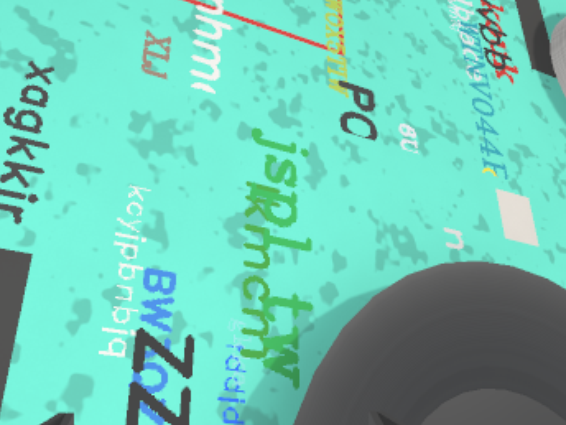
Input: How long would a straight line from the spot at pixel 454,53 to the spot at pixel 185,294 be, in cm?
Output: Close to 19 centimetres.
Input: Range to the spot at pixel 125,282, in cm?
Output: I'd estimate 16.7 centimetres.
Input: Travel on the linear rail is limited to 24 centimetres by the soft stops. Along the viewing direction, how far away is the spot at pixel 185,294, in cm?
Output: 17.5 centimetres.
